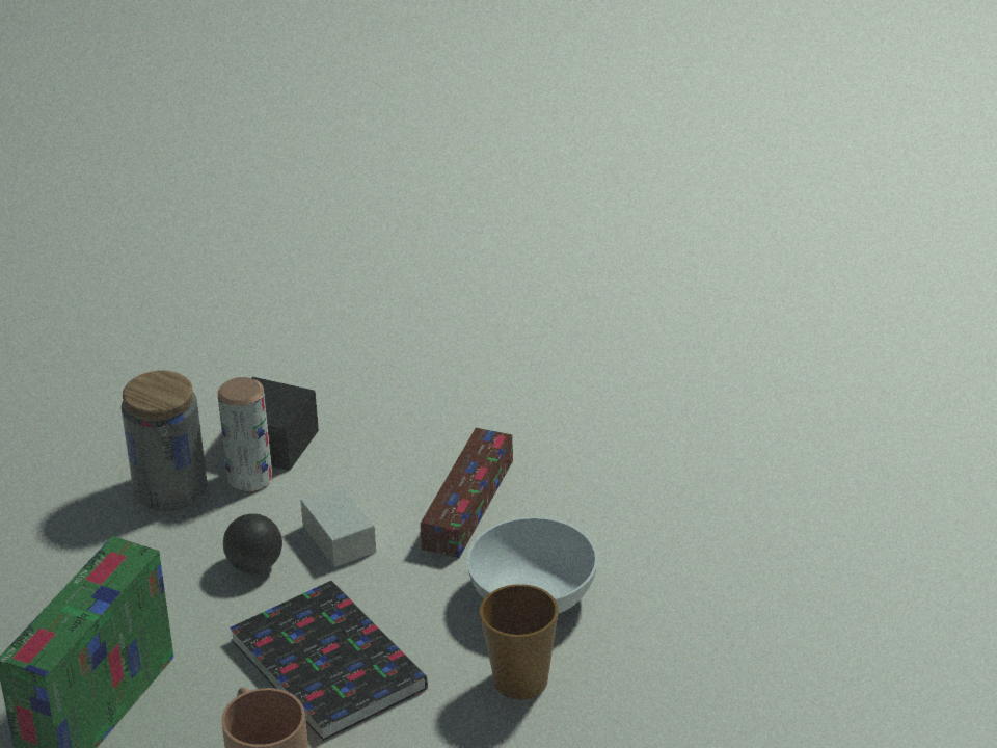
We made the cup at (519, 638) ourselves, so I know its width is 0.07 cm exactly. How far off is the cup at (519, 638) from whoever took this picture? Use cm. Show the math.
0.07 cm can't be right, so I'll go by the picture.
True span ≈ 6.9 cm
Edge pixels: (486, 641), (553, 641)
Span in pixels = 553 − 486 = 67 px
Focal length ≈ 2510 px
Distance from the camera = focal length × true span ÷ span in pixels = 2510 × 6.9 ÷ 67 = 258.5 cm
